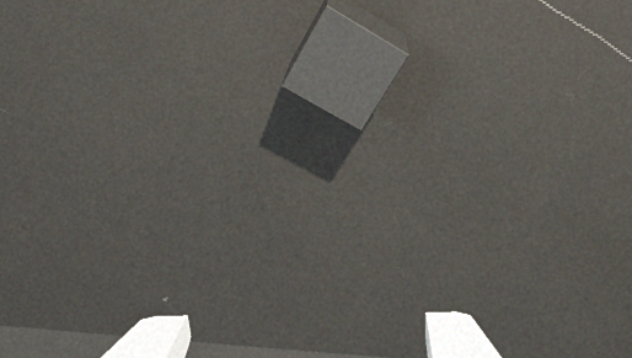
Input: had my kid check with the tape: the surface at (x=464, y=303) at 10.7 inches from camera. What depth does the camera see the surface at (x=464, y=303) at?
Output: 10.7 inches
